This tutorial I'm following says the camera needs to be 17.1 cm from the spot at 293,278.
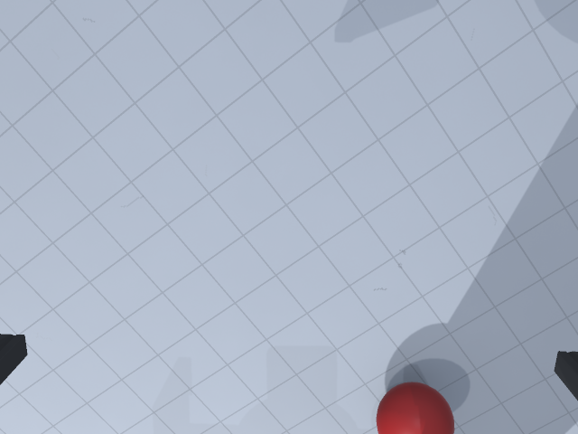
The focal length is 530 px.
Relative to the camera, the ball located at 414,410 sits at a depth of 25.8 cm.
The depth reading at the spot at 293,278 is 27.2 cm.
